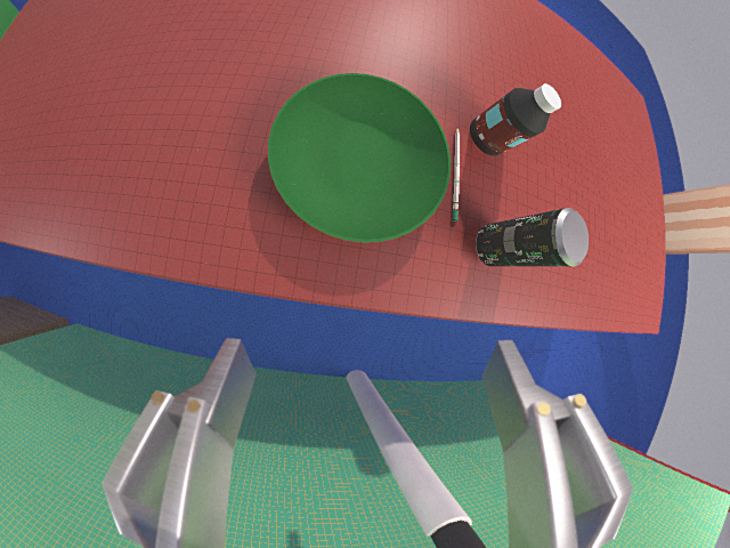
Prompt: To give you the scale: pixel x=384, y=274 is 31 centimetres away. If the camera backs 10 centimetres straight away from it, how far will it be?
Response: 41 centimetres

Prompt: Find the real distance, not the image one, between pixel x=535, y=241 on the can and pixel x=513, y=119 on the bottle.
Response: approximately 14.2 centimetres

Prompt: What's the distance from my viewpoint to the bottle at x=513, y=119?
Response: approximately 25.5 centimetres

